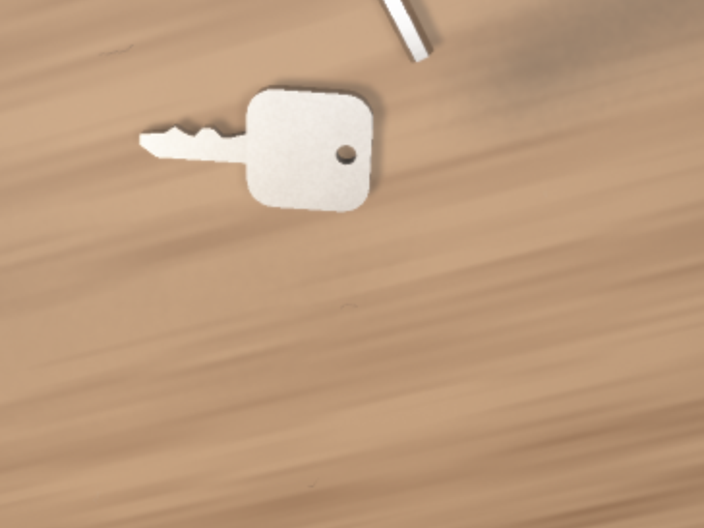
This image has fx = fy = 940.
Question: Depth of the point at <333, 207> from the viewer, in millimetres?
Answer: about 186mm

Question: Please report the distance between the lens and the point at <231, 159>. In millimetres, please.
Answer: about 183mm

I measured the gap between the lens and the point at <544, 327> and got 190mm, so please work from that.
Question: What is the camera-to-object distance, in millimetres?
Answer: 190mm

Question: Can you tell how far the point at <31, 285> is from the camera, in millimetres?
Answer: about 193mm

